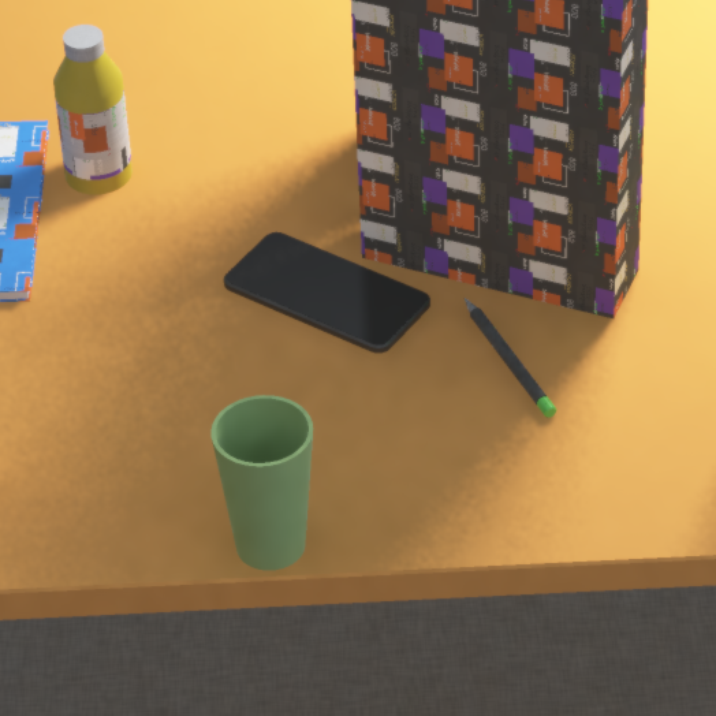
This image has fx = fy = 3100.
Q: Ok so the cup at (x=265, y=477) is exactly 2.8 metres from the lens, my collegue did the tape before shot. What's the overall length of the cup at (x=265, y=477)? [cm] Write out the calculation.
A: Distance = 280.0 cm (from the question)
Edge pixels: (261, 395), (261, 569)
Size in the image = 569 - 395 = 174 px
Physical size = distance * size in the image / focal length = 280.0 * 174 / 3100 = 15.7 cm
